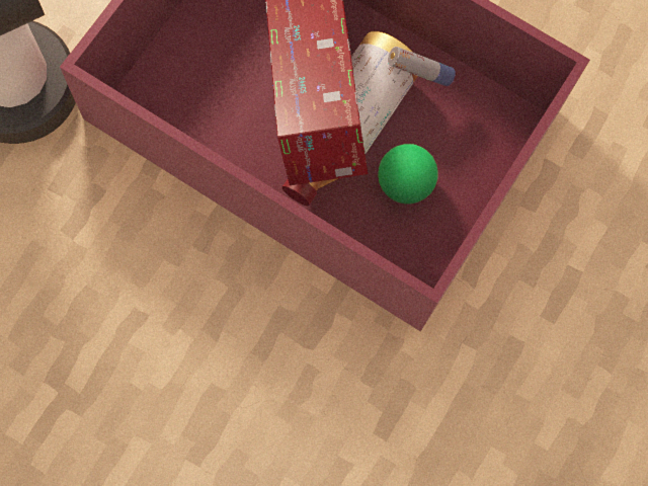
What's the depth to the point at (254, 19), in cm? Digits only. 113.3
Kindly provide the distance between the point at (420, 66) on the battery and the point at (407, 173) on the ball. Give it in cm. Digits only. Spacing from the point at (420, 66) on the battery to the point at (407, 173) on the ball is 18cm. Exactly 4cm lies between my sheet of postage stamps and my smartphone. 18
